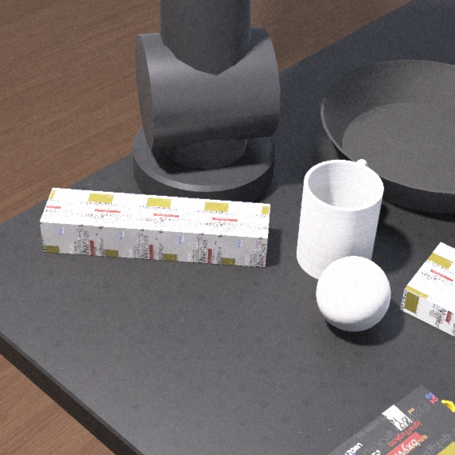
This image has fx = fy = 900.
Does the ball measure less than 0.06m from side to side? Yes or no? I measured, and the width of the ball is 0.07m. No
